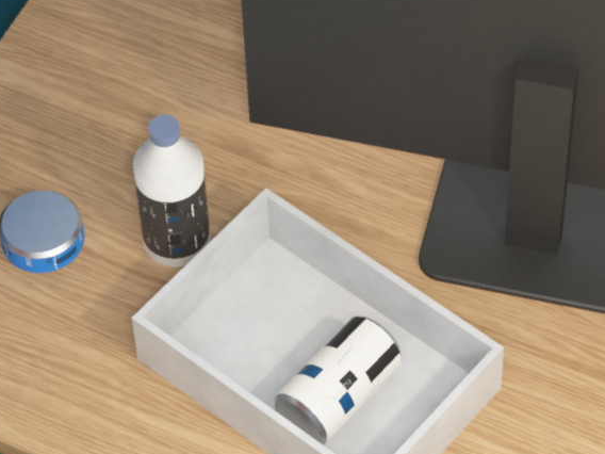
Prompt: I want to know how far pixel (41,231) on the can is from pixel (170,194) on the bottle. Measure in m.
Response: About 0.17 m

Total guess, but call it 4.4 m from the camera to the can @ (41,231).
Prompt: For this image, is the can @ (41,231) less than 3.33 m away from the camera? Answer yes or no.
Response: Yes

